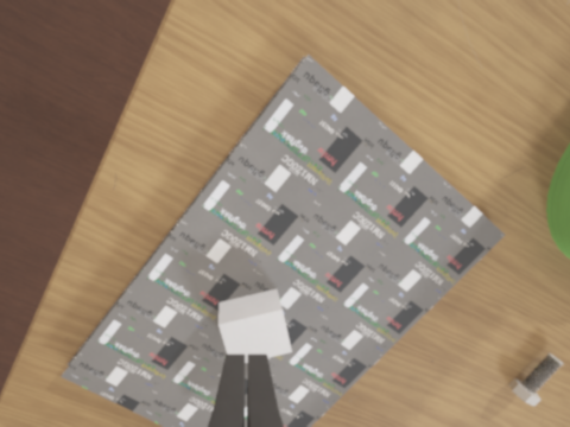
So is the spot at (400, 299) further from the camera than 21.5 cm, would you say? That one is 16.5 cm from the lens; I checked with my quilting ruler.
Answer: nope
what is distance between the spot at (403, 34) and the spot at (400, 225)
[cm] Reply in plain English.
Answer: Straight line: 7.1 cm.
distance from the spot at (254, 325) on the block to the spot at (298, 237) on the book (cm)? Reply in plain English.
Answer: Straight line: 3.7 cm.
